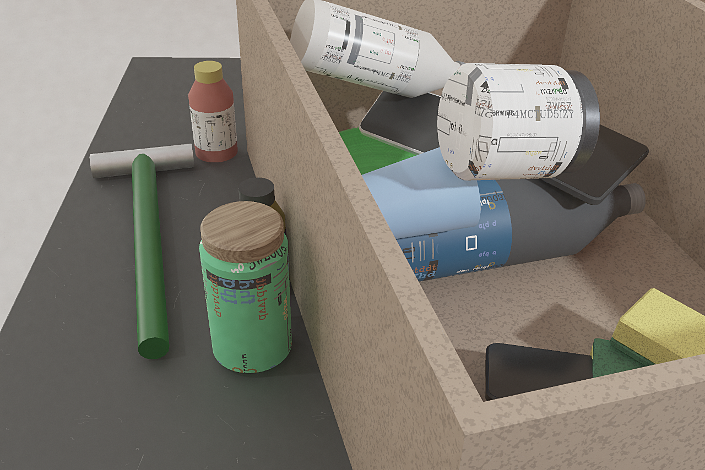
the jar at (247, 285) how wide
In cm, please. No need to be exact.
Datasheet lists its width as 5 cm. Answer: 5 cm.
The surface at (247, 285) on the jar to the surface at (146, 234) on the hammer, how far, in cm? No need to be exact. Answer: About 16 cm.
